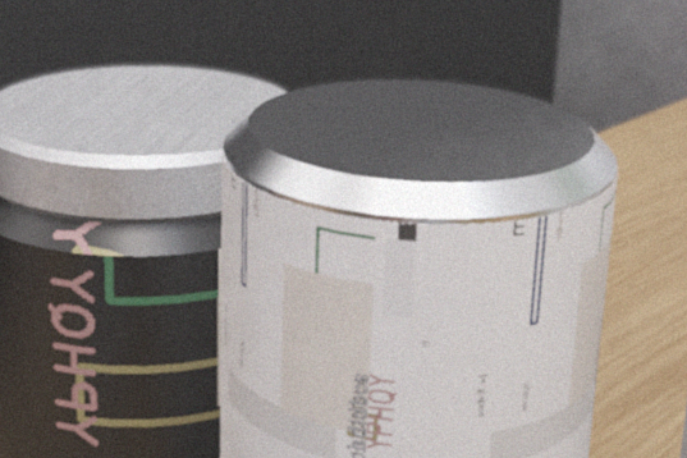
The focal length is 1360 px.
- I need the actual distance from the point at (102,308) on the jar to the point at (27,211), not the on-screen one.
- around 2.7 centimeters
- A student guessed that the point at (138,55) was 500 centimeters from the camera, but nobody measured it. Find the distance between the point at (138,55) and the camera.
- around 263.7 centimeters
